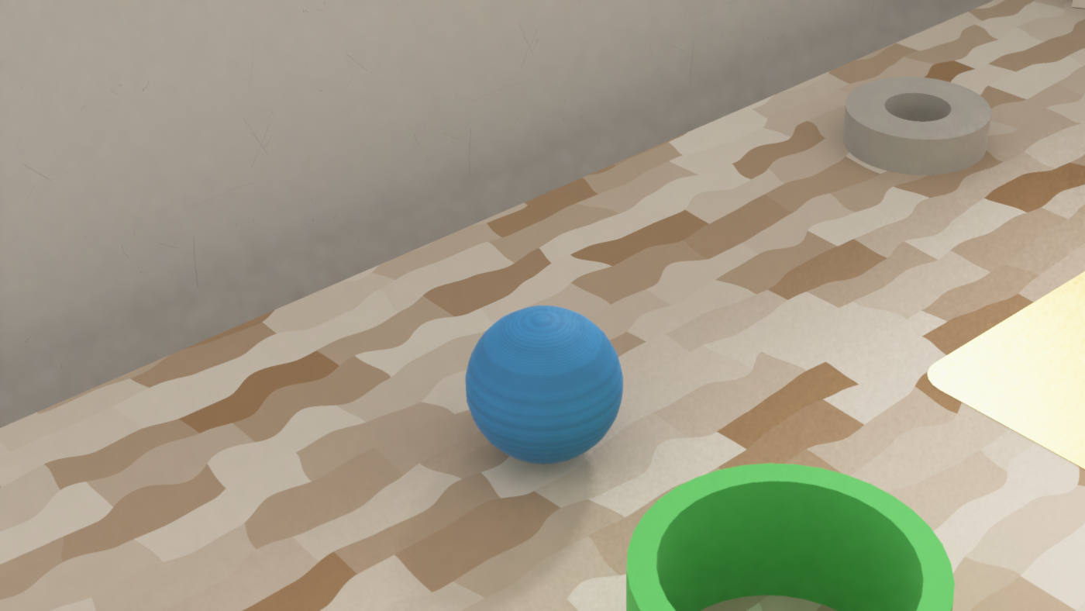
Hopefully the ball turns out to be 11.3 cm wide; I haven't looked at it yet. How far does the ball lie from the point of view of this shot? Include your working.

True size ≈ 5.5 cm
Opposite edges: (466, 384), (622, 384)
Size in the image = 622 − 466 = 156 px
Focal length ≈ 1540 px
Depth = focal length × true size / size in the image = 1540 × 5.5 / 156 = 54.3 cm
